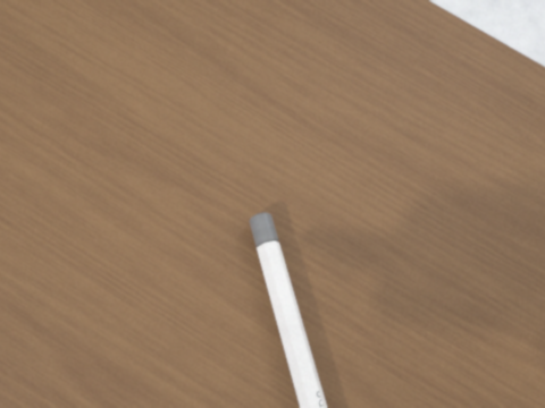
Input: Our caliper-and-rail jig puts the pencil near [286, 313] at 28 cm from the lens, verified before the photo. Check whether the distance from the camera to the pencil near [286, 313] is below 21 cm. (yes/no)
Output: no
